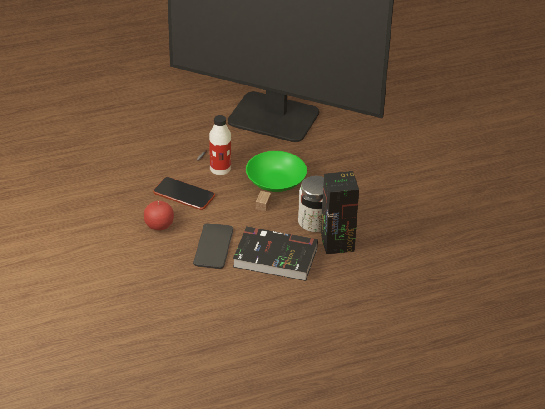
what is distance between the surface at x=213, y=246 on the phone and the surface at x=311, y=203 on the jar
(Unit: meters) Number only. 0.26
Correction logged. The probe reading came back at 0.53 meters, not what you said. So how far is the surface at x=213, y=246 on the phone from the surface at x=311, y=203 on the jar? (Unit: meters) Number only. 0.53
